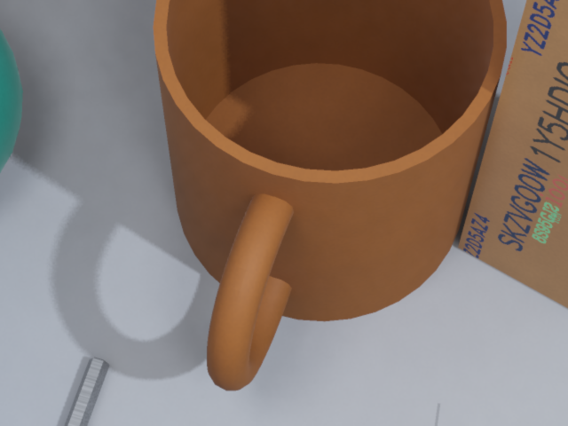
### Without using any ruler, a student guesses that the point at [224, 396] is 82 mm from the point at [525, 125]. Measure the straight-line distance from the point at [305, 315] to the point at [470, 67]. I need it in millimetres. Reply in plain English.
Straight line: 79 mm.

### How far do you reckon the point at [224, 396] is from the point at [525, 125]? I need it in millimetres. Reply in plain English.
Roughly 112 mm.

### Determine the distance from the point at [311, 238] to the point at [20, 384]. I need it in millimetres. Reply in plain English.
It's about 94 mm.

